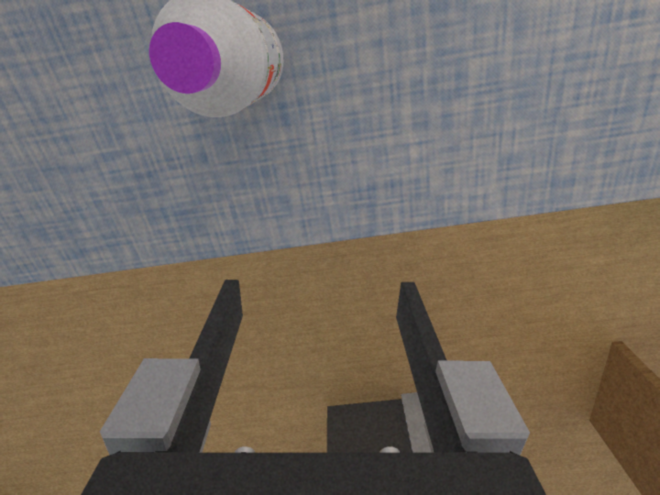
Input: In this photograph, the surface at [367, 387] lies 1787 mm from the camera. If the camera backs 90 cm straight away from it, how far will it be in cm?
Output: 268.7 cm
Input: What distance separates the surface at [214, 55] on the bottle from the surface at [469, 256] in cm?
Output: 140.4 cm
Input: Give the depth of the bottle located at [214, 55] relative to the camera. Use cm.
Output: 17.1 cm
